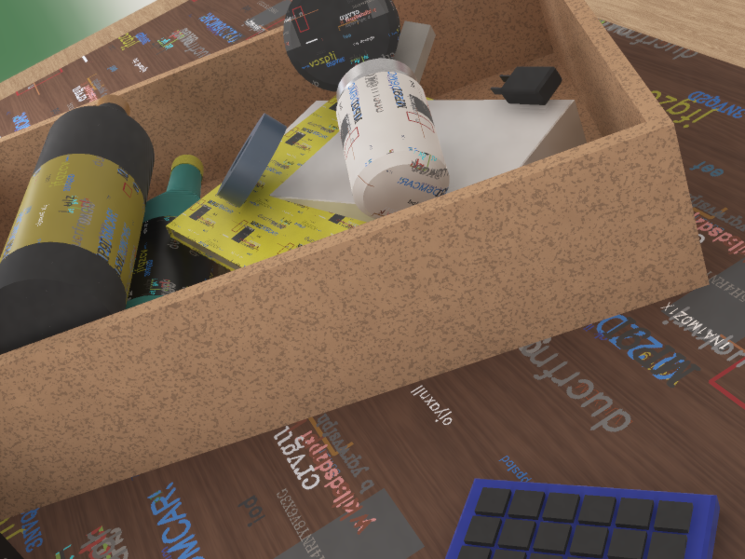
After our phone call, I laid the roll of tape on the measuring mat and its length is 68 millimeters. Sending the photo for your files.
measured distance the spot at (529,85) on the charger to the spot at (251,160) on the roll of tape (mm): 205
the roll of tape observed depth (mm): 708
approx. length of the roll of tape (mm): 68
